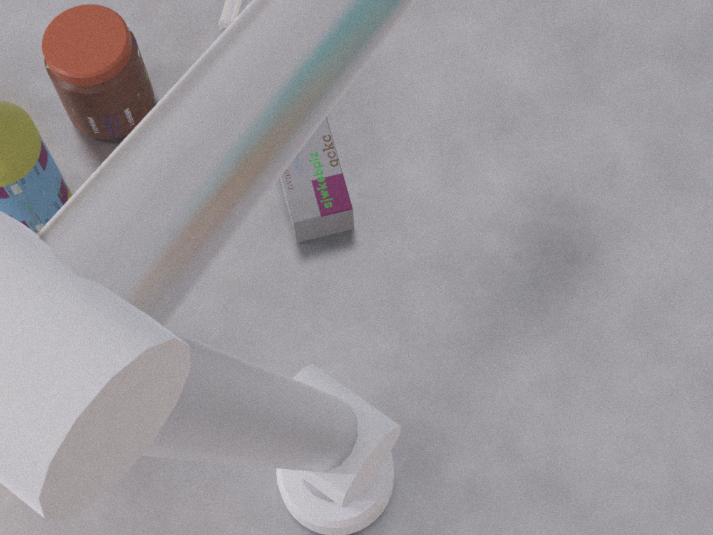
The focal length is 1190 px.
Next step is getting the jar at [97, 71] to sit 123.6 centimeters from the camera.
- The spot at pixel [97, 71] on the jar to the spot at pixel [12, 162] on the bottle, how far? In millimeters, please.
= 101
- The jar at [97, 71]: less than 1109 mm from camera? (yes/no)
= yes
